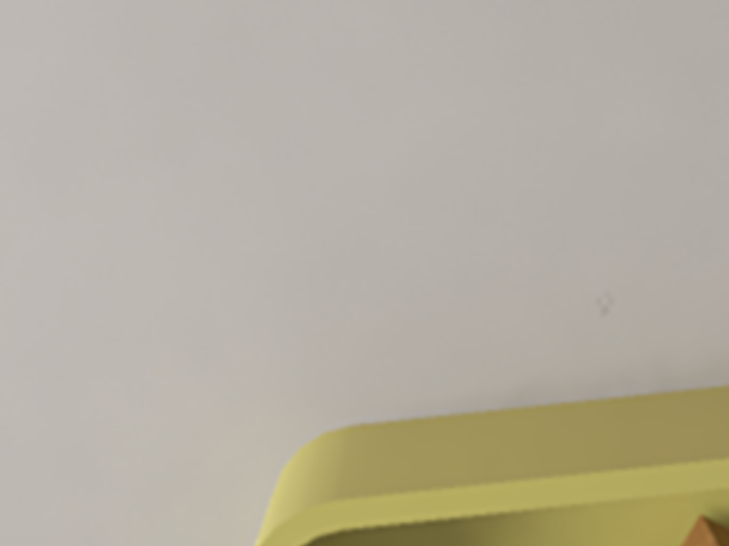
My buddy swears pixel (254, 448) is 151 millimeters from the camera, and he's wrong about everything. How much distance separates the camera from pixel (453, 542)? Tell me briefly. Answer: Pixel (453, 542) is at a depth of 204 millimeters.
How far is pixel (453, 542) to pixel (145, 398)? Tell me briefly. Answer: Going straight from pixel (453, 542) to pixel (145, 398) covers 56 millimeters.
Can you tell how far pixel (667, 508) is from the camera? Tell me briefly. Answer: Along the camera's viewing axis, pixel (667, 508) is 201 millimeters out.
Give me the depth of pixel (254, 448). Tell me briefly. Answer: The distance from the camera to pixel (254, 448) is 206 millimeters.
